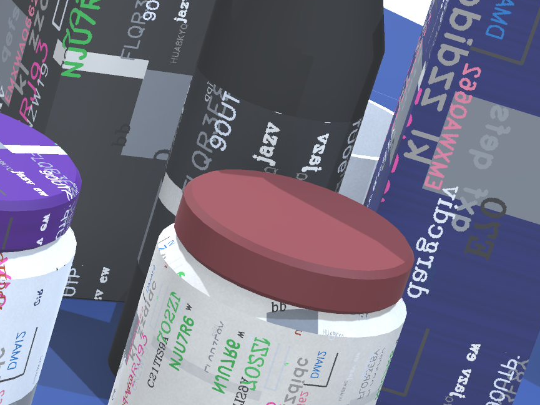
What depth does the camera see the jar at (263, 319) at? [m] about 0.673 m
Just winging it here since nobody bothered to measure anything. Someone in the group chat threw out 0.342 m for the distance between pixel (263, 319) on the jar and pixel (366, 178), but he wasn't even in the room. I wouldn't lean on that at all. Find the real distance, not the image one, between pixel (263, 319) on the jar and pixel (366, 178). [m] about 0.179 m
